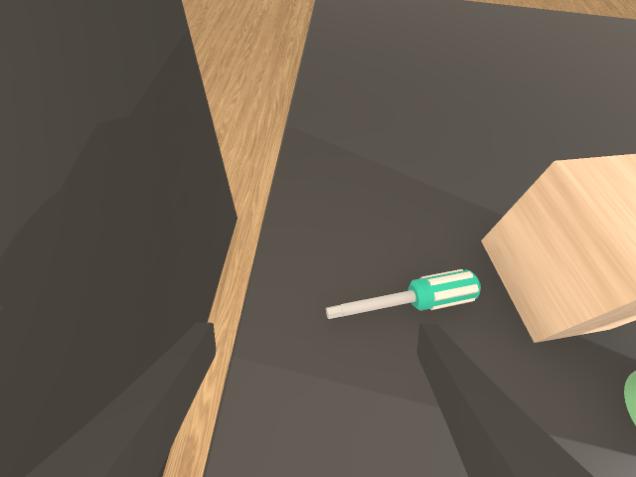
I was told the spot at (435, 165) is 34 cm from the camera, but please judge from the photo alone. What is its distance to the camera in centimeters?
30.8
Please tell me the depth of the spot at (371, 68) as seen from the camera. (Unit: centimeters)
39.5
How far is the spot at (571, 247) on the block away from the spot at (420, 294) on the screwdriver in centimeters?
8.8
